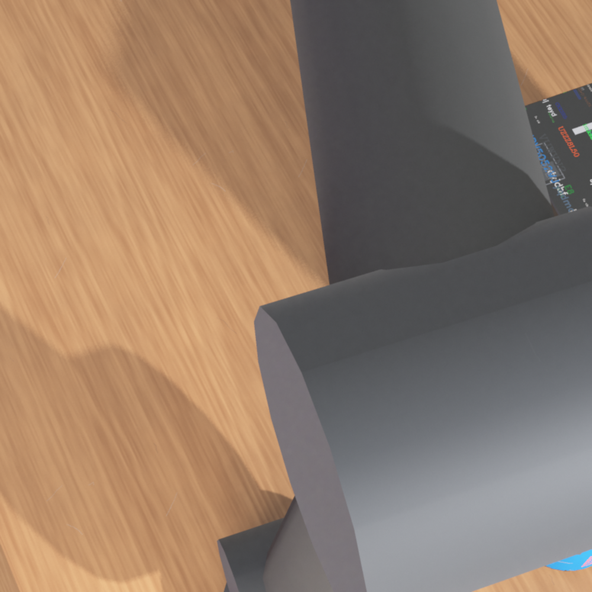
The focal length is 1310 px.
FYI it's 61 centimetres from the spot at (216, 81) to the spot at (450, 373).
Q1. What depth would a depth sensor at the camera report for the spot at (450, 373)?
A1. 24 centimetres

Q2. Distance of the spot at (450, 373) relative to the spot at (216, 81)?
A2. 61 centimetres

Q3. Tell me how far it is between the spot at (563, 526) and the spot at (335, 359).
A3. 5.4 centimetres

